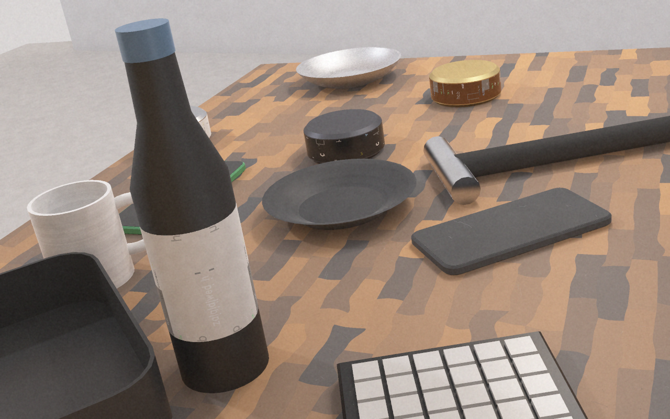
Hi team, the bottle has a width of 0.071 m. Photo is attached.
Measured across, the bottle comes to 0.071 m.
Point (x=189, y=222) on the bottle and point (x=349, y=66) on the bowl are 0.891 m apart.
